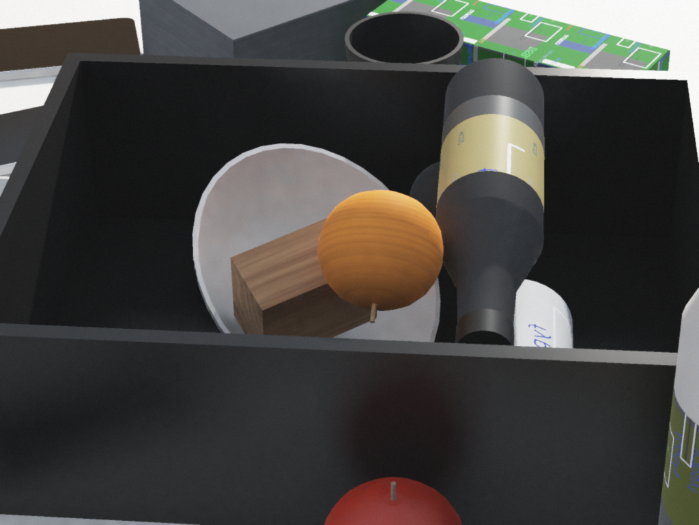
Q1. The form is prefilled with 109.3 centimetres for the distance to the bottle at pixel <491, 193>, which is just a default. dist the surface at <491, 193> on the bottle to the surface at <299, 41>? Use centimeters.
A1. about 37.2 centimetres

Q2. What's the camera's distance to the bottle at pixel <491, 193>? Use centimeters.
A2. about 96.2 centimetres

